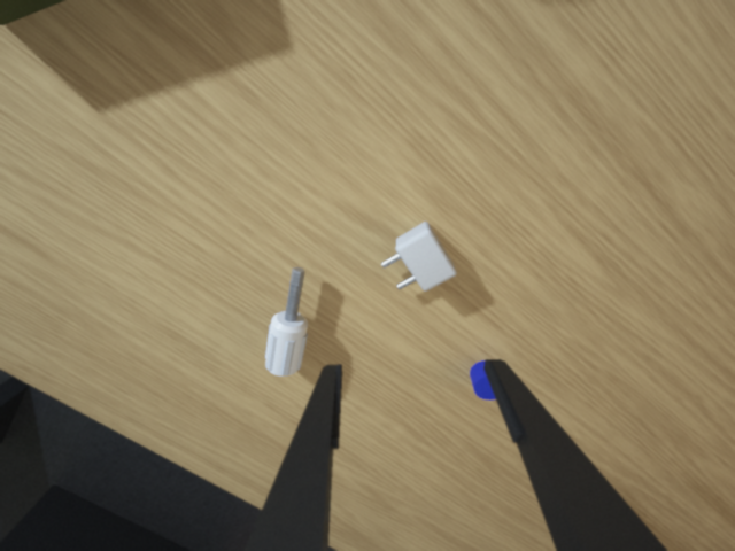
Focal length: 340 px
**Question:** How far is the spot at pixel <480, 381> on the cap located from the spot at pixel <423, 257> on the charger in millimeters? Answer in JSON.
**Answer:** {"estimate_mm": 110}

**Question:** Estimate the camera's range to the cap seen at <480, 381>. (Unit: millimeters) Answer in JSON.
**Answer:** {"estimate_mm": 253}

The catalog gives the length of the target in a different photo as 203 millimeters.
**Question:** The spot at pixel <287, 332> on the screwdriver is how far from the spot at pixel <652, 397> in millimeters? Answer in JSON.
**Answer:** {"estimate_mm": 284}

